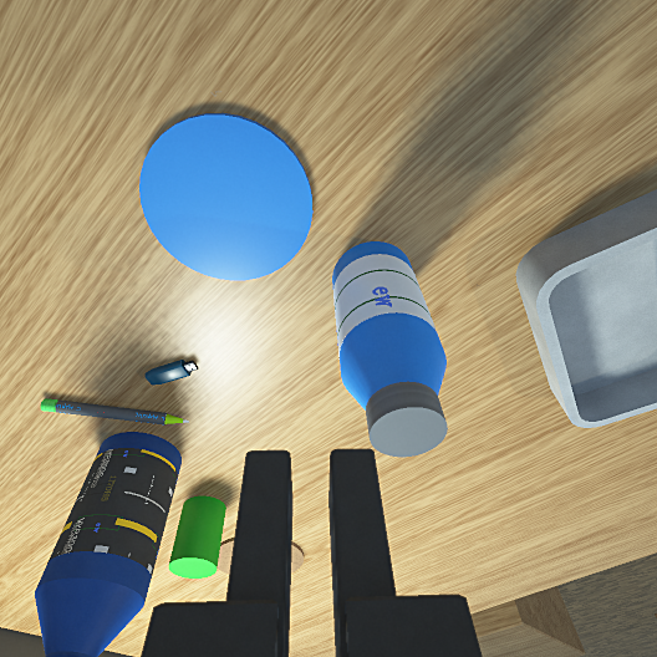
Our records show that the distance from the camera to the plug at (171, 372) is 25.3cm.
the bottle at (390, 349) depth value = 15.4cm
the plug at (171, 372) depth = 25.3cm
